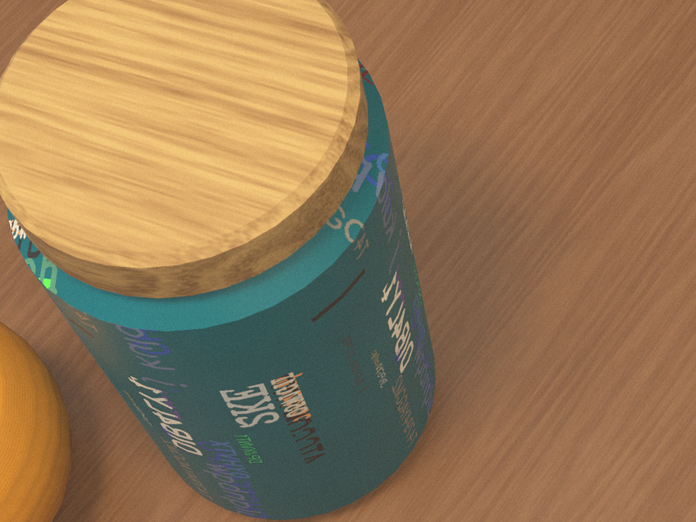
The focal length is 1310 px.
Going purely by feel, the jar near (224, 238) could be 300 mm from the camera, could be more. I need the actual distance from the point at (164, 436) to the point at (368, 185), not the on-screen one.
about 87 mm
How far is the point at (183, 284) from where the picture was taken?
about 229 mm
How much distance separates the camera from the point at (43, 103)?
about 243 mm
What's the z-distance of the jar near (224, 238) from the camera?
about 223 mm
